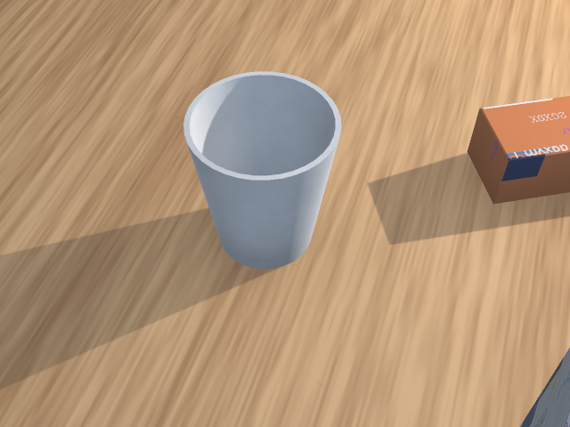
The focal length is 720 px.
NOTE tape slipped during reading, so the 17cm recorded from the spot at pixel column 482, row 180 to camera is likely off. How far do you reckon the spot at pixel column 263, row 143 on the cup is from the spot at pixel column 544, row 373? Roughly 20cm in a straight line.
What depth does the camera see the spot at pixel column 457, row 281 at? It's about 41.5cm away.
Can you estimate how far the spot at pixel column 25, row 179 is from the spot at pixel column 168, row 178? roughly 9.2cm
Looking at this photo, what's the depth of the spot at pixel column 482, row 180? I'd estimate 46.3cm.
